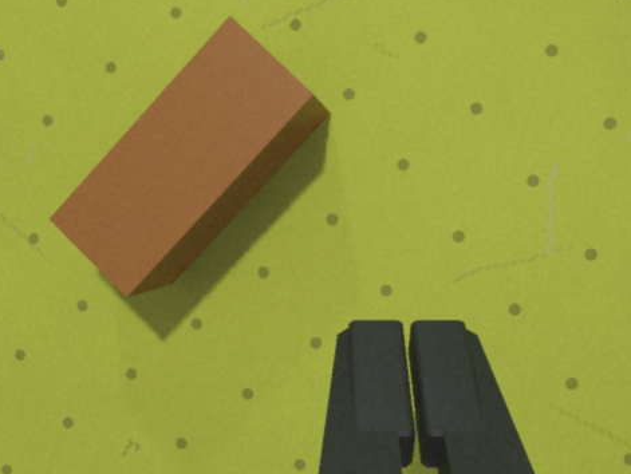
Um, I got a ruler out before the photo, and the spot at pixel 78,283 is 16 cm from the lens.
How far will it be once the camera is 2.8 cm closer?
13.2 cm.
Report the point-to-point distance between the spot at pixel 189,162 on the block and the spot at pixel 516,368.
8 cm.
